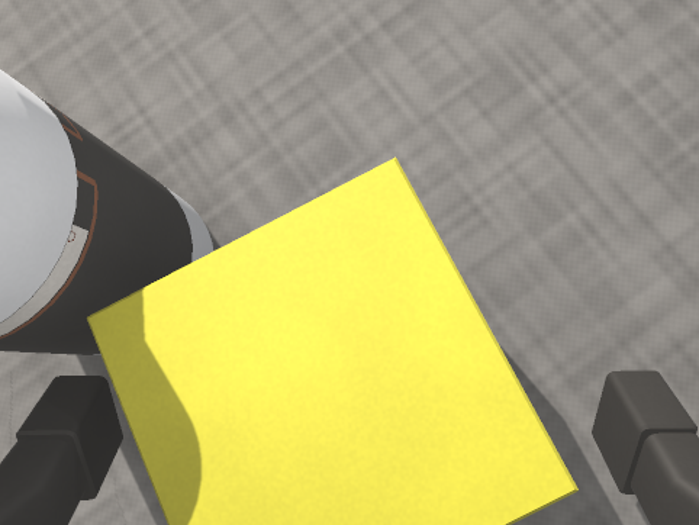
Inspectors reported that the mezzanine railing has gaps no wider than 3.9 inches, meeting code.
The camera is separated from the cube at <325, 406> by 3.4 inches.
